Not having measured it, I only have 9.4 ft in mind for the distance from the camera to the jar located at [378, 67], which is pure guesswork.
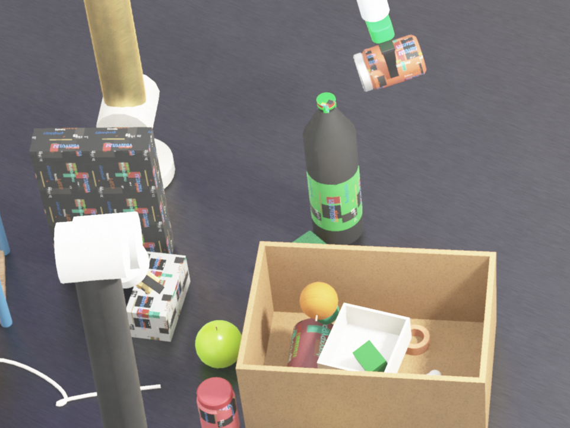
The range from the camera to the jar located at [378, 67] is 10.6 ft.
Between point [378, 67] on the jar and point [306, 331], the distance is 1.5 ft.
